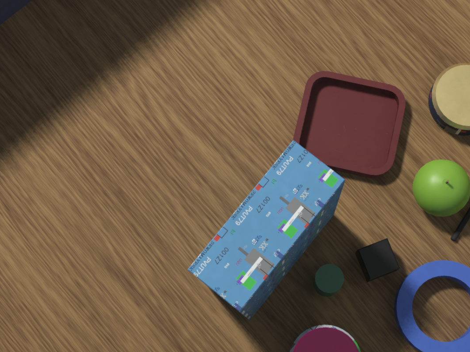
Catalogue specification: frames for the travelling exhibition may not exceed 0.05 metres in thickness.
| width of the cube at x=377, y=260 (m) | 0.04 |
